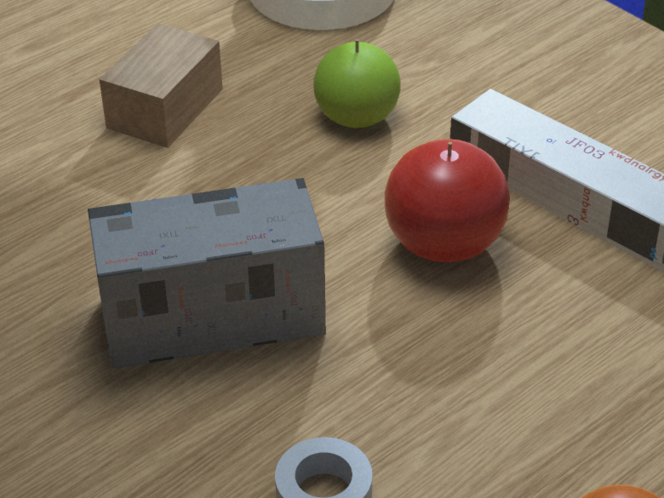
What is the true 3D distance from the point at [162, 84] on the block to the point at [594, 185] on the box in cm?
31.4 centimeters
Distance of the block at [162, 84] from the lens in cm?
104.4 centimeters
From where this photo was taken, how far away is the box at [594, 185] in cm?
96.7 centimeters
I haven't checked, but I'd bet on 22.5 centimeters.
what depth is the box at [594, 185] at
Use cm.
96.7 centimeters
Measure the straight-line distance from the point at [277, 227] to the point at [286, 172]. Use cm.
16.8 centimeters
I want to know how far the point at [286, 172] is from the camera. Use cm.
104 centimeters
